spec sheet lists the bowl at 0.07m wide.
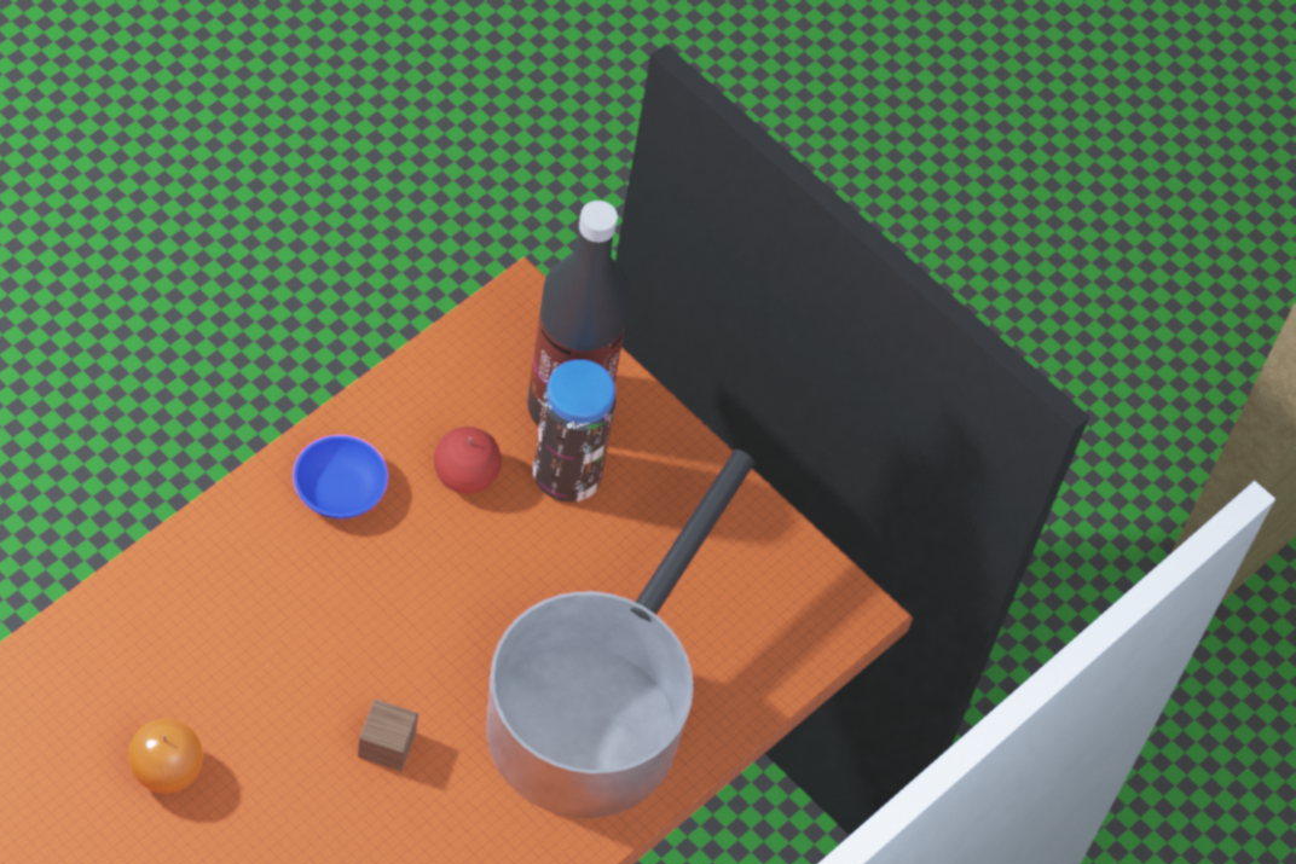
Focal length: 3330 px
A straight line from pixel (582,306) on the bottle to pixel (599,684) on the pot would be 0.28m long.
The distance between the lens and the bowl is 2.54m.
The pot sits 2.47m from the camera.
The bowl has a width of 0.07m.
